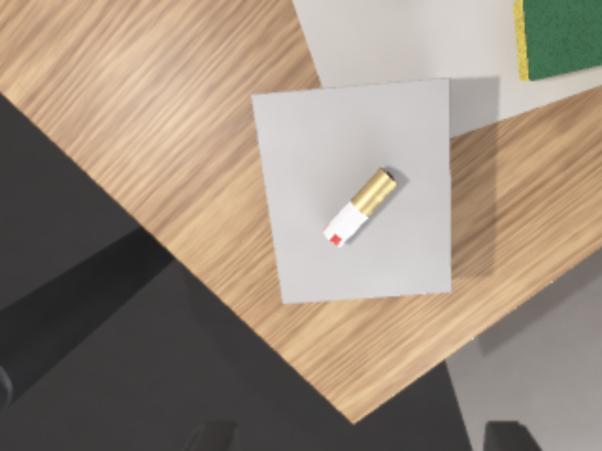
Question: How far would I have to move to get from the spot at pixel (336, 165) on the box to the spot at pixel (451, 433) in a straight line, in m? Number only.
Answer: 1.177

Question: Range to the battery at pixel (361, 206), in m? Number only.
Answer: 0.36

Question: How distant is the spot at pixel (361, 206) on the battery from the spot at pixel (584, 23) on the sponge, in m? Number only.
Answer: 0.219

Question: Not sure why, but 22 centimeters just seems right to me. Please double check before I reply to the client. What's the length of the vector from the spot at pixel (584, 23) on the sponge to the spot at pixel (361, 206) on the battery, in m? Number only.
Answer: 0.219

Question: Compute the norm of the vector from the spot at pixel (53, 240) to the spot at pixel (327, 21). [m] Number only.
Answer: 1.07

